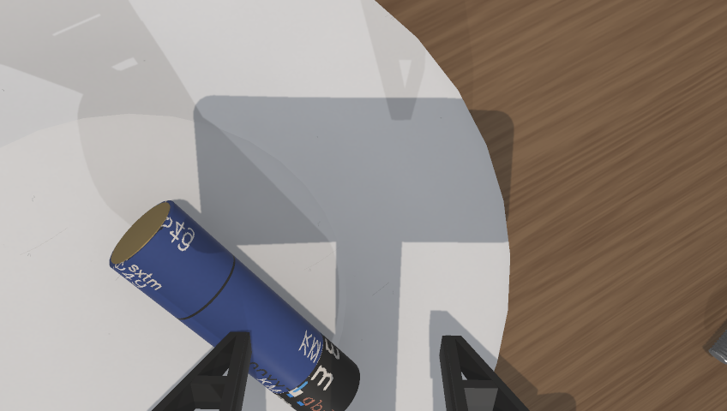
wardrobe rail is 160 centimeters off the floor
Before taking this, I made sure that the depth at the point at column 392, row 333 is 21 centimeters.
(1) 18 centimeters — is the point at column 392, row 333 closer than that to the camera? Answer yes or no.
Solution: no
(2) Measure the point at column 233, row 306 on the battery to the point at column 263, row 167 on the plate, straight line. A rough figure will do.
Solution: about 4 centimeters
